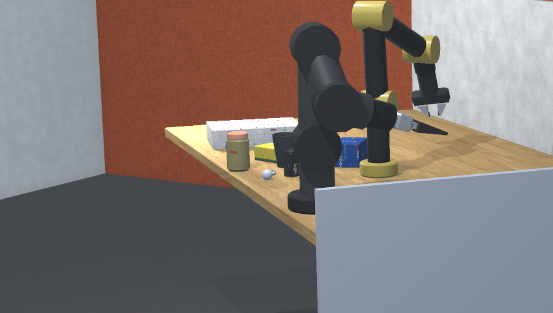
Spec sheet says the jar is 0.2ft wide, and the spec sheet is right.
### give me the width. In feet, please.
0.2ft

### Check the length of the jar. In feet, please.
0.4ft

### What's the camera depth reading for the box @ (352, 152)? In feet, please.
11.5ft

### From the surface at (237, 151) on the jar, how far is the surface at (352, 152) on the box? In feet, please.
1ft

